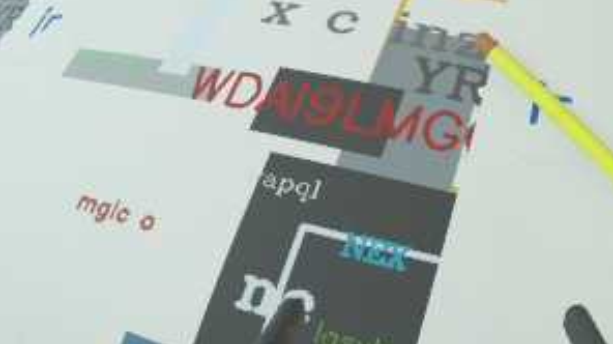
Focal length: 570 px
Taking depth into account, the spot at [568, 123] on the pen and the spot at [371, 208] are 8.5 centimetres apart.
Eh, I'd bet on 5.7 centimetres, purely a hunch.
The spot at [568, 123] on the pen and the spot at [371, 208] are 8.5 centimetres apart.
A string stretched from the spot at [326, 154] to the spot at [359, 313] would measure 6.6 centimetres.
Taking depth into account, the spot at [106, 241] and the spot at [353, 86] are 12.2 centimetres apart.
